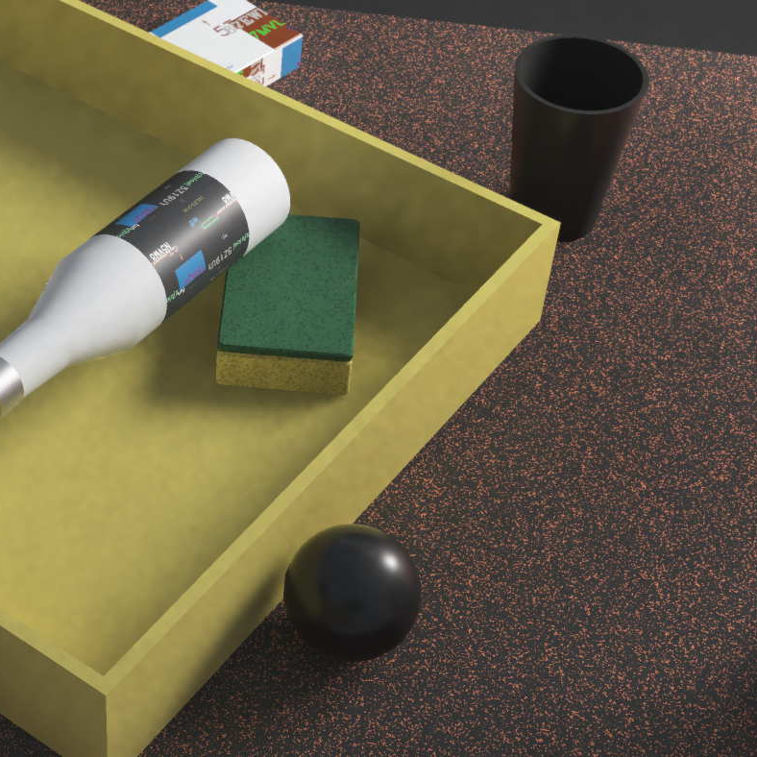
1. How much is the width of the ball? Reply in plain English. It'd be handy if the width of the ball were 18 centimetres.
7 centimetres
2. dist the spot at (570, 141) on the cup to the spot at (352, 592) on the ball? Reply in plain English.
approx 34 centimetres
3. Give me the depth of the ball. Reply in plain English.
It's about 89 centimetres away.
